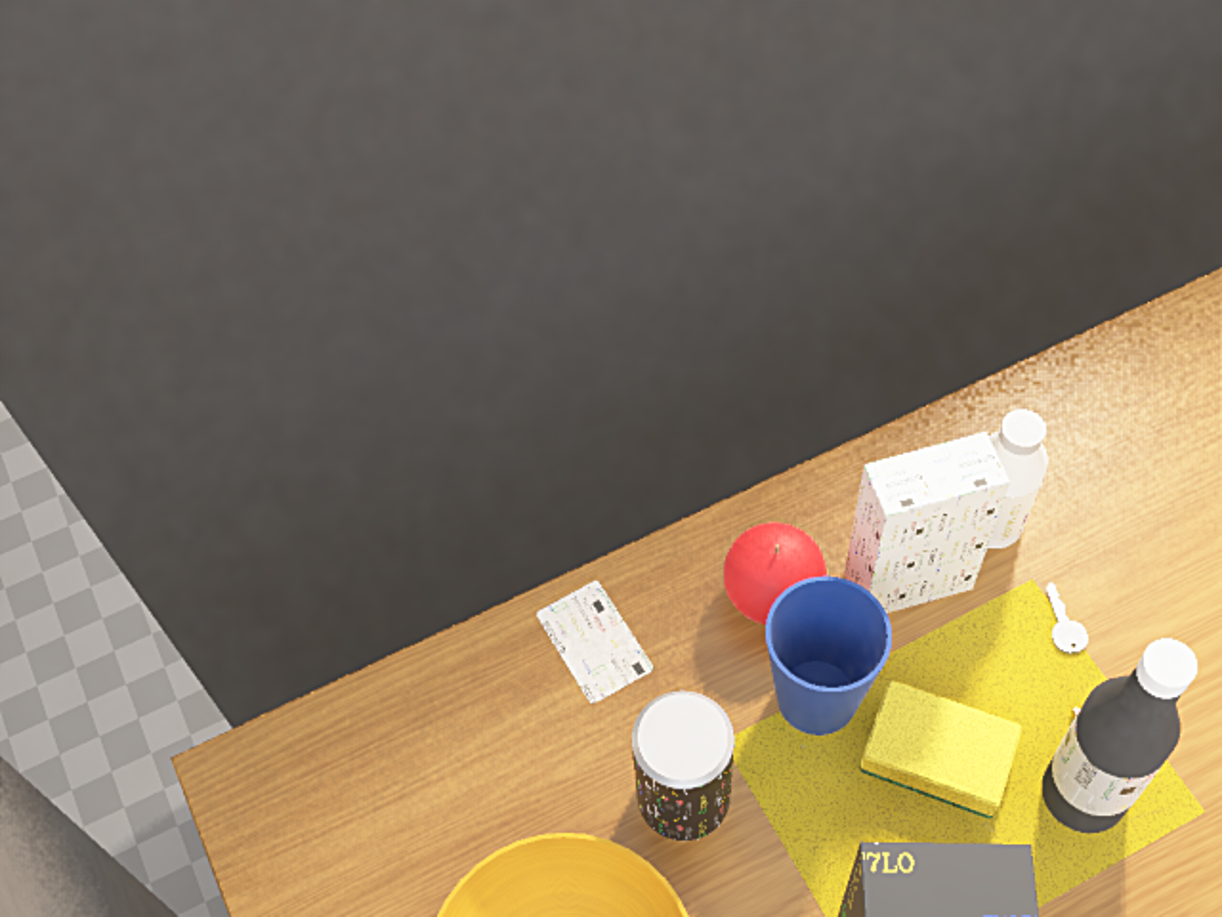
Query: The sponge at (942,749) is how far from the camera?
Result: 110 centimeters
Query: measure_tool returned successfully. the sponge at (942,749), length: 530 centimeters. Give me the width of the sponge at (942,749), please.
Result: 7 centimeters
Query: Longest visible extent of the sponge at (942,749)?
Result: Roughly 10 centimeters. The 530 centimeters figure must have the wrong number or unit.
